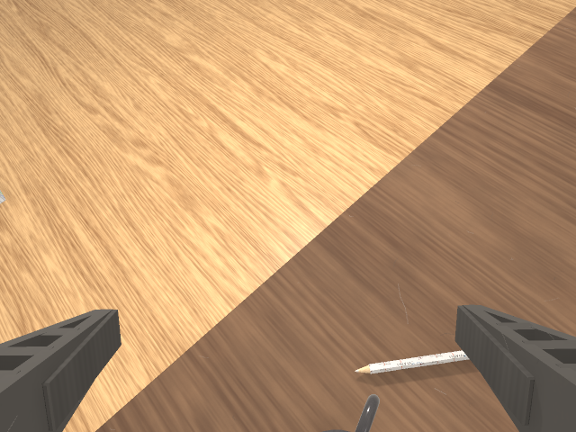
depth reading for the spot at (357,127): 1609 millimetres
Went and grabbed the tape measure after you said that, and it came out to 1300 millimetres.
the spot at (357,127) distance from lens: 1300 millimetres
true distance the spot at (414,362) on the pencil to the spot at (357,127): 1059 millimetres
